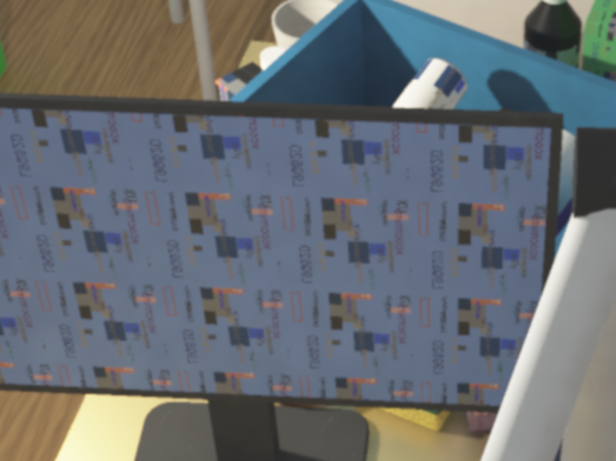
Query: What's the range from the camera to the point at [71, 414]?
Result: 2.596 m
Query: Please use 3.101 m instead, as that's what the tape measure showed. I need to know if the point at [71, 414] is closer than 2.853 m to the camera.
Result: nope
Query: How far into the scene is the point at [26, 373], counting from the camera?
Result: 1.682 m
